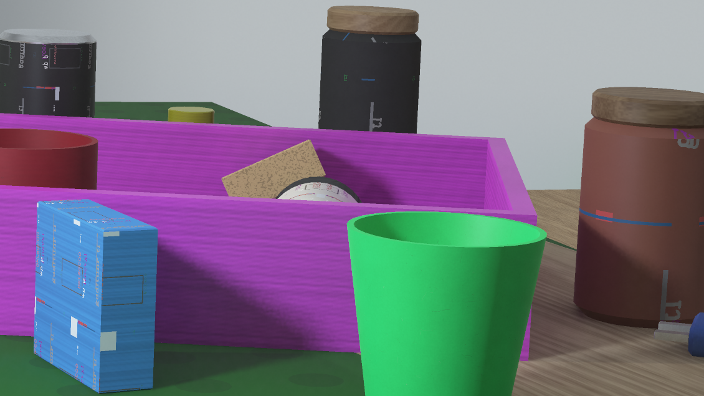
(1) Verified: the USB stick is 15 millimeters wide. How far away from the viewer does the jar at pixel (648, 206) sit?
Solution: 1133 millimeters
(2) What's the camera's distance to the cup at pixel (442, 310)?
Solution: 893 millimeters
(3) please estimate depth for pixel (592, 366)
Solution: 1054 millimeters
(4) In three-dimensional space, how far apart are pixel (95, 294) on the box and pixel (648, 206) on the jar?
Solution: 334 millimeters
